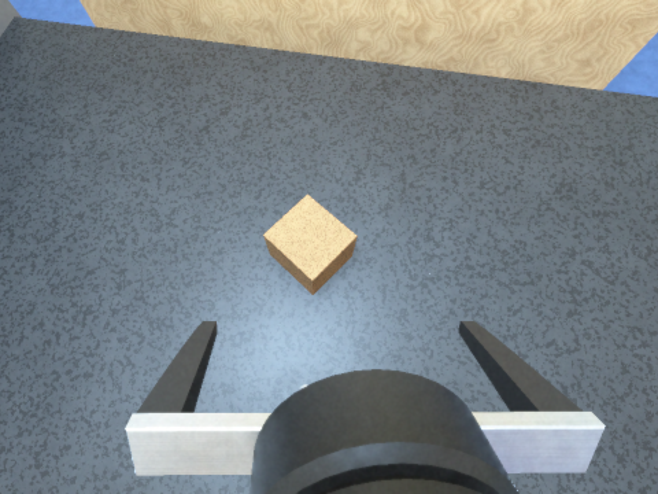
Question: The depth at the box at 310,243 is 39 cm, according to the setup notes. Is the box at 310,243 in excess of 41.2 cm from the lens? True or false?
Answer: false

